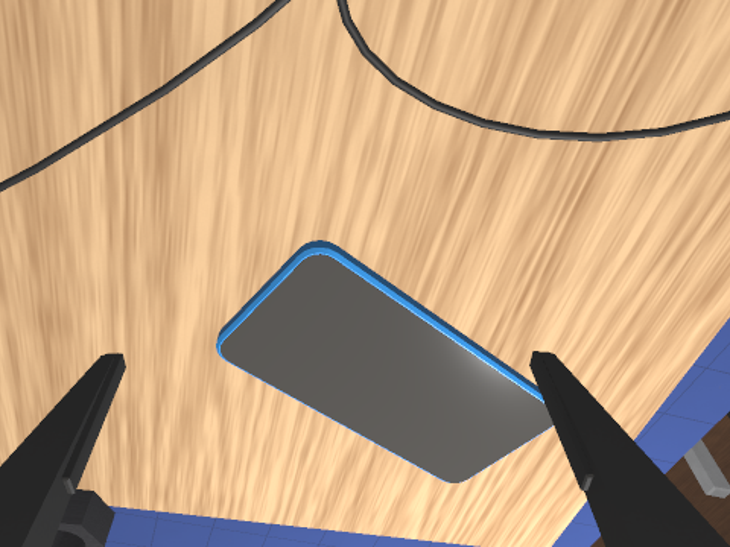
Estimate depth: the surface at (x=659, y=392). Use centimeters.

Approx. 28.7 cm.

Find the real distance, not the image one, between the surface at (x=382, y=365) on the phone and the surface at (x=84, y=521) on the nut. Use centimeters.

Approx. 18.4 cm.

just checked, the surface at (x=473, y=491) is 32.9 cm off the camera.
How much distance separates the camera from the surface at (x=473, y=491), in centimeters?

32.9 cm.

